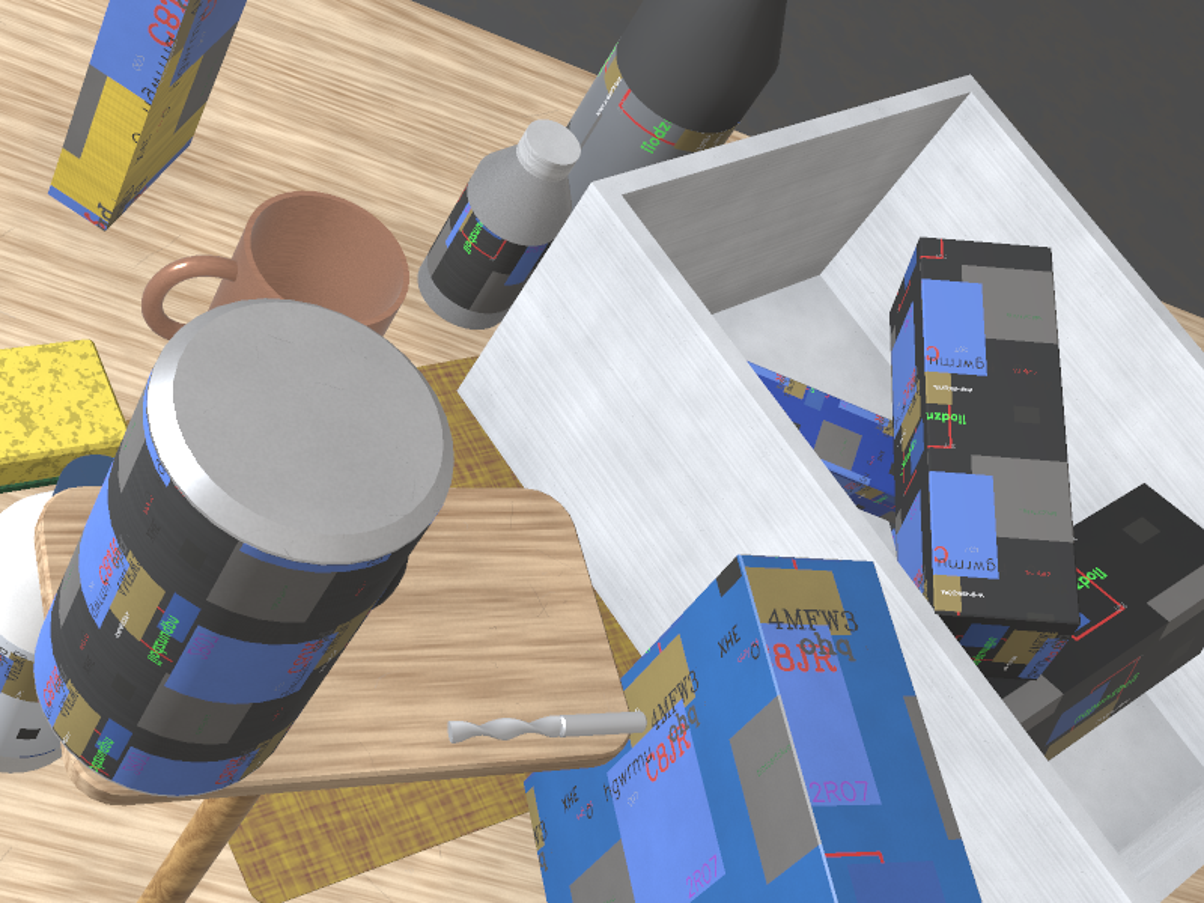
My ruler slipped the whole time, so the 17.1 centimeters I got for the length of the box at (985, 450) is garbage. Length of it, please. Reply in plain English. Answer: The true length of the box at (985, 450), not its pixel size, is 20.7 centimeters.
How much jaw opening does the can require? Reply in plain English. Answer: The width across the can works out to 6.3 centimeters.
